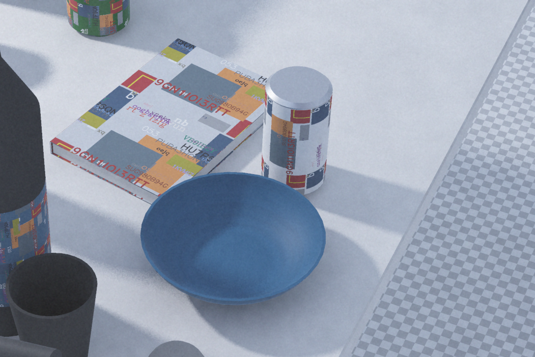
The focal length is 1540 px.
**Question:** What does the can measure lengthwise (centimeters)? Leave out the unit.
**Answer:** 12

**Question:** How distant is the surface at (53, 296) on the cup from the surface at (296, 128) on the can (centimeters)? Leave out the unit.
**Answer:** 30

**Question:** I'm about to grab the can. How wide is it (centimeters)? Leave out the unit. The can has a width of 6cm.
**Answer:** 6

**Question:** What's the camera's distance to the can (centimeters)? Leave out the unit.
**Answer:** 139

